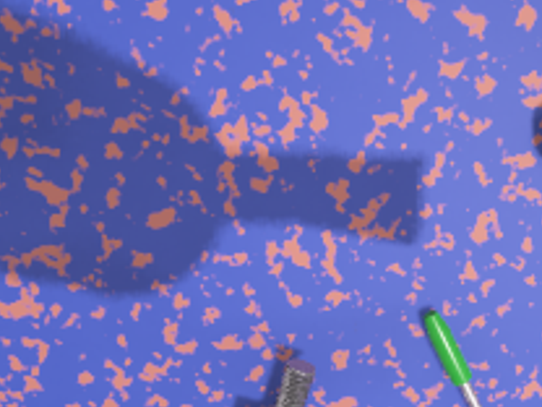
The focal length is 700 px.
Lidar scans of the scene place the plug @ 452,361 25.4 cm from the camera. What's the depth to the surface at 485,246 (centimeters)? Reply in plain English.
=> The depth is 25.2 cm.
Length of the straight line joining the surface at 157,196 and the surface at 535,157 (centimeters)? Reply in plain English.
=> I get 13.6 cm.
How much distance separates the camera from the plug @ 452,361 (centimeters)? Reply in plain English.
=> The depth is 25.4 cm.
